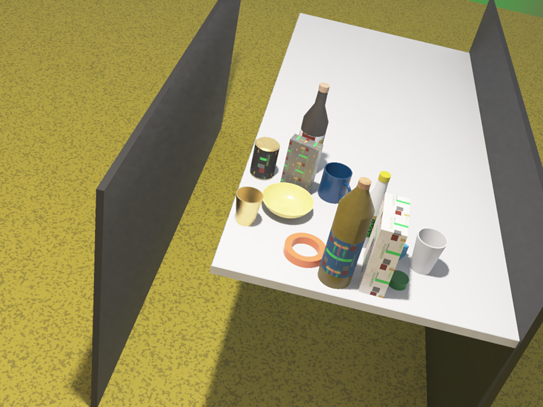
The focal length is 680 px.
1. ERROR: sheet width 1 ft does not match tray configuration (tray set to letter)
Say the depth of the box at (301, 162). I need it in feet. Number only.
6.4
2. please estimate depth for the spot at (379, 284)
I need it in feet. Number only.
5.6
